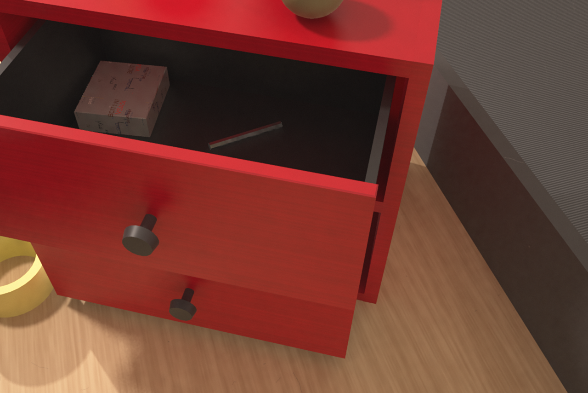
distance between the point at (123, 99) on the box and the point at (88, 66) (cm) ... 6.4
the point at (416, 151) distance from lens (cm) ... 90.2
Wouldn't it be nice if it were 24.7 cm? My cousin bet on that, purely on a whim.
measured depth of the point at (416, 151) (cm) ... 90.2
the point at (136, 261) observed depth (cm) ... 54
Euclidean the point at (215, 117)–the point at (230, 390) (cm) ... 29.2
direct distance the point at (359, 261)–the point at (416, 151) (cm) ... 46.9
